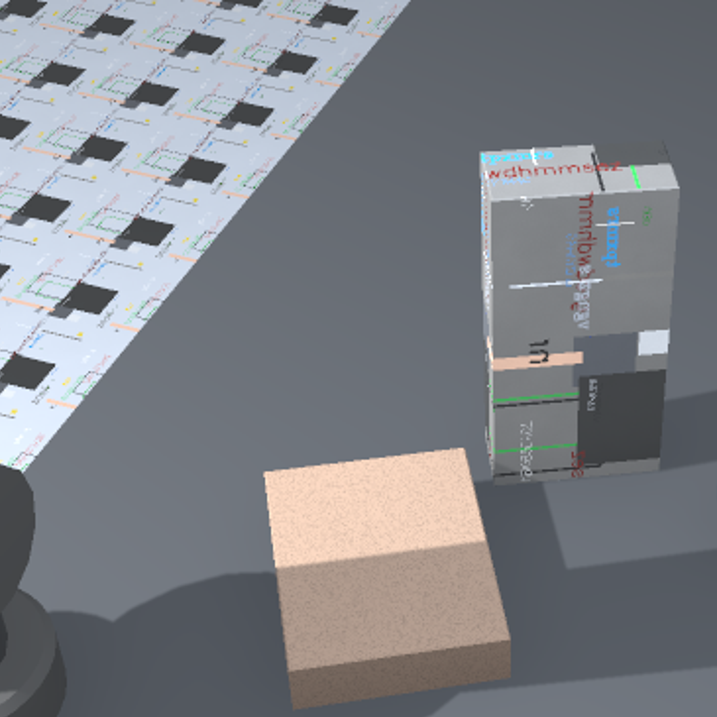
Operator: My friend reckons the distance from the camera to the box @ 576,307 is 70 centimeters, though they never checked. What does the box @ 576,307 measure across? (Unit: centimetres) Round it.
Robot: 9 centimeters
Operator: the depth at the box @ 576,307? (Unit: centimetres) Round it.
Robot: 83 centimeters
